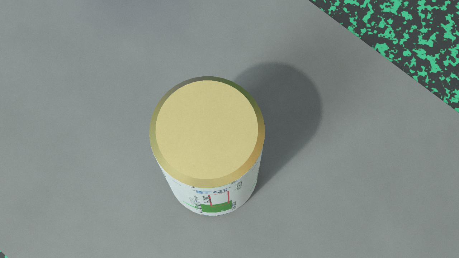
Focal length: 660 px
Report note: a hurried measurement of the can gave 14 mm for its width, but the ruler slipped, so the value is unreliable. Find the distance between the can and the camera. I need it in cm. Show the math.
True span ≈ 6.4 cm
Edge pixels: (149, 135), (261, 155)
Span in pixels = √((261 − 149)² + (155 − 135)²) = 114 px
Depth = focal length × true span ÷ span in pixels = 660 × 6.4 ÷ 114 = 37.1 cm
